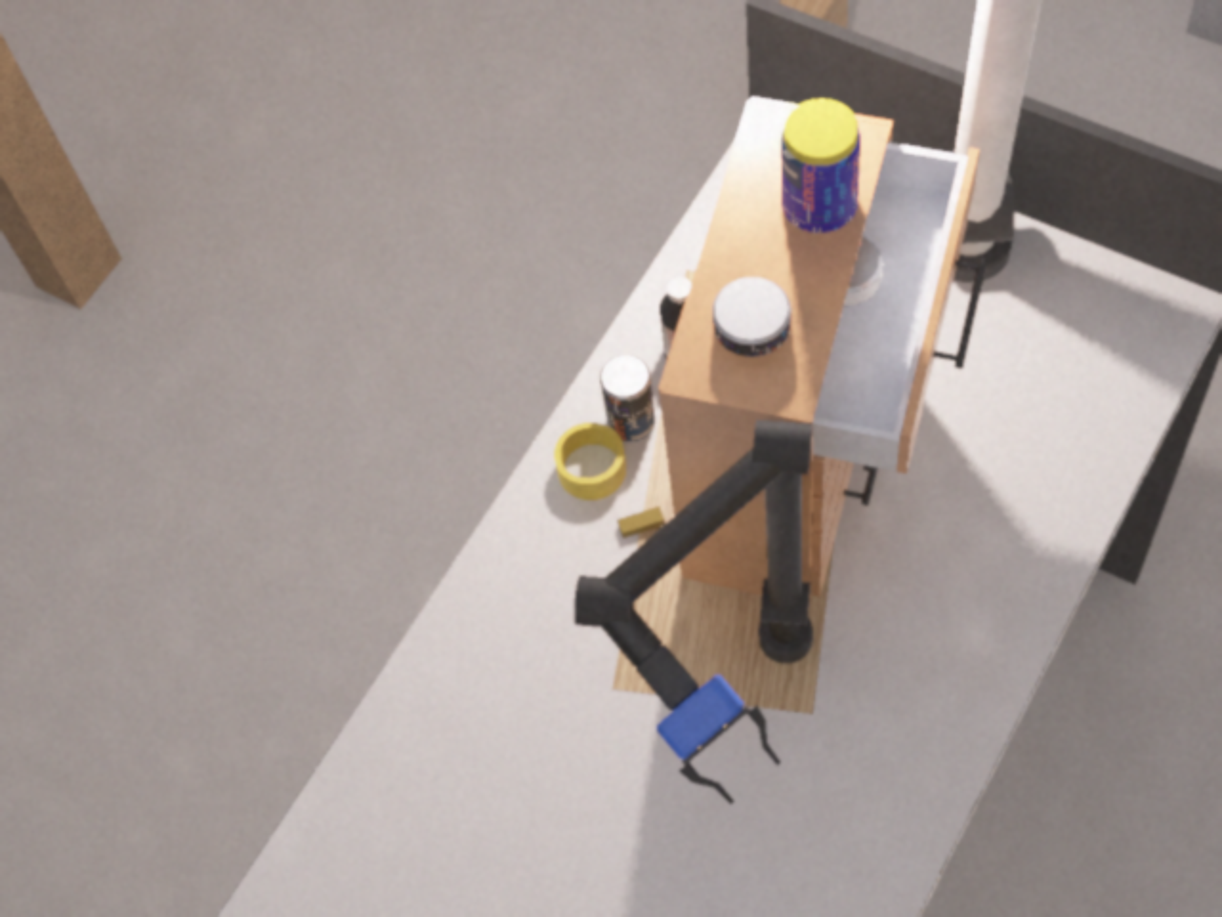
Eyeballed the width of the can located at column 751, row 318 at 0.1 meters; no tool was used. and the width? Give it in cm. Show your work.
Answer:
Distance ≈ 205.6 cm
Edges: (713, 317), (789, 317)
Apparent size = 789 - 713 = 76 px
Focal length ≈ 1920 px
Actual size = distance · apparent size / focal length = 205.6 · 76 / 1920 = 8.1 cm
